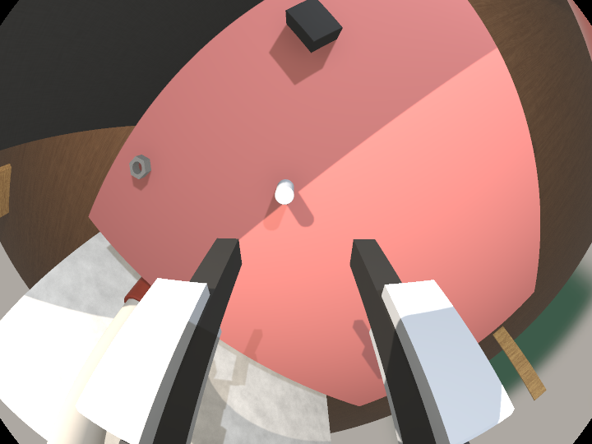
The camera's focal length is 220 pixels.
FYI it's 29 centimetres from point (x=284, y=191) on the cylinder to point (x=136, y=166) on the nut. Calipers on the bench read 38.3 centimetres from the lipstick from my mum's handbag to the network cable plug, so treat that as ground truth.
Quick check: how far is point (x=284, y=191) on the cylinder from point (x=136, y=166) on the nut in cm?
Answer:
Point (x=284, y=191) on the cylinder and point (x=136, y=166) on the nut are 29 centimetres apart.
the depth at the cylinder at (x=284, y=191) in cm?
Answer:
The cylinder at (x=284, y=191) has a depth from the camera of 31.8 centimetres.
